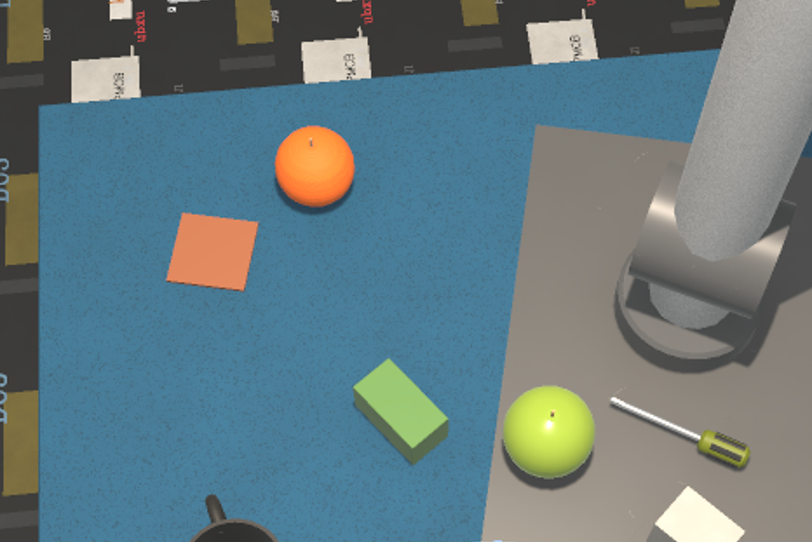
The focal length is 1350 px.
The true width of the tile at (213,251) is 7 cm.
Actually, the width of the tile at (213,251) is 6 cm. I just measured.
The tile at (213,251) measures 6 cm across.
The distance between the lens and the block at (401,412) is 97 cm.
